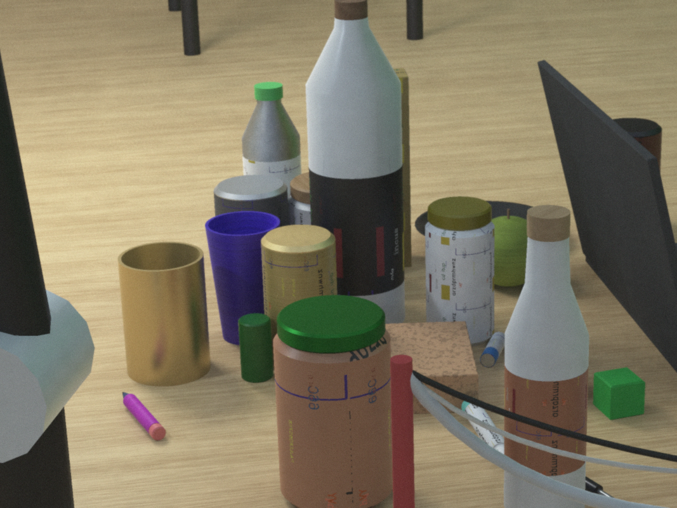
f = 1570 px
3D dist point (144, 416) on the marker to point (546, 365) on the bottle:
375mm
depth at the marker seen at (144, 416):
1312mm
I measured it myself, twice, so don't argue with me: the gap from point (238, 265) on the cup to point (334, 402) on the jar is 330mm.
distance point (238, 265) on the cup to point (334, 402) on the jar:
330mm
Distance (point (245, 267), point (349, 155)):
138mm
